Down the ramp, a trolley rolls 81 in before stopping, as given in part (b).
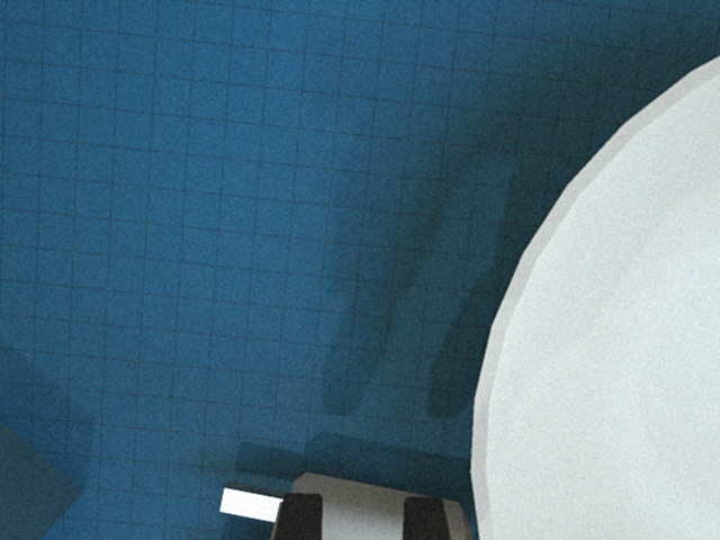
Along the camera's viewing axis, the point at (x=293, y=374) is 6.6 in out.
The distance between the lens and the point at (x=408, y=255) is 6.5 in.
